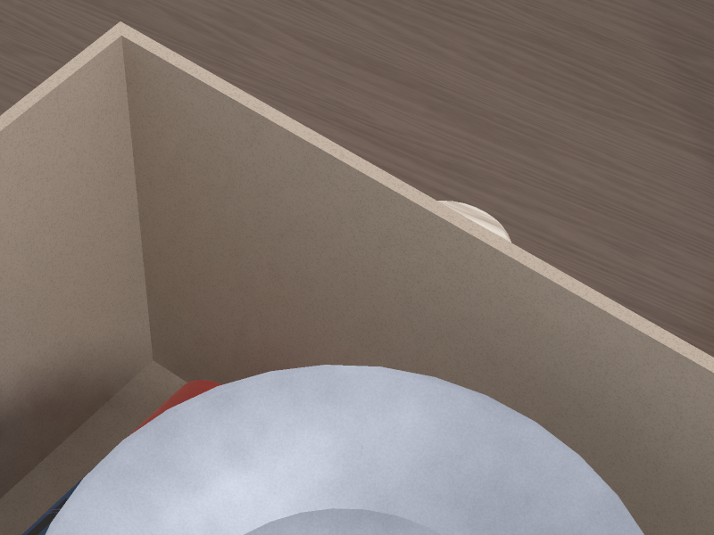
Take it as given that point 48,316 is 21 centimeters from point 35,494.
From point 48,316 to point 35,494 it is 21 centimeters.
